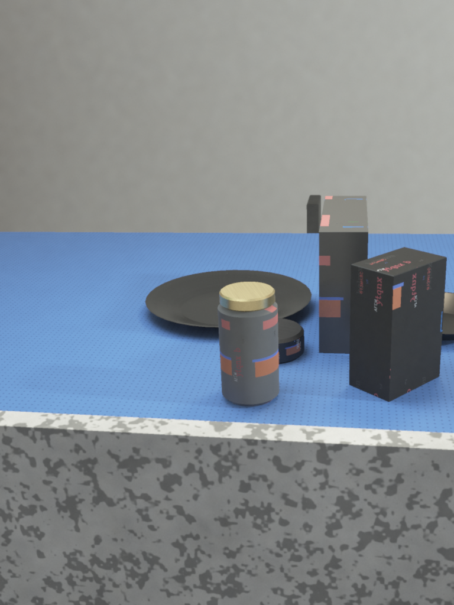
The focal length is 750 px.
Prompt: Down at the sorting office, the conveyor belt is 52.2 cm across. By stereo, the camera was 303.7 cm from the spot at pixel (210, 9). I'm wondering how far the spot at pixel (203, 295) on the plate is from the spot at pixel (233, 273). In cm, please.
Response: It comes to 7 cm.

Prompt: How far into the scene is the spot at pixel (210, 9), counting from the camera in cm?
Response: You said it's 303.7 cm.

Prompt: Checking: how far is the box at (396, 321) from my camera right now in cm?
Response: It's 73.8 cm away.

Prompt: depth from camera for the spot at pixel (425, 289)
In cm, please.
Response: 75.6 cm from the camera.

